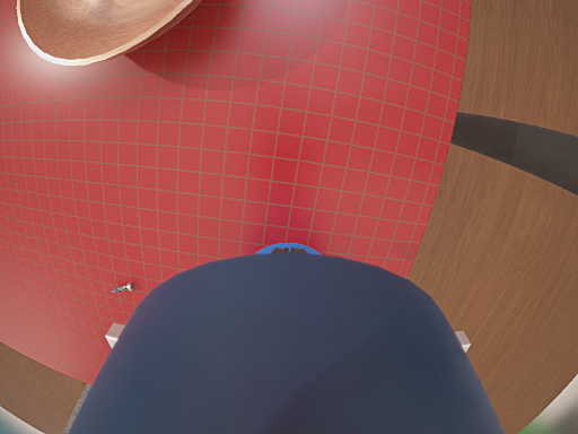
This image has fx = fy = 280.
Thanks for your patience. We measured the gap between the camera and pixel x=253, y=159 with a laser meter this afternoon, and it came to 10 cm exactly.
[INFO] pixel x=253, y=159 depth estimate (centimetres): 10
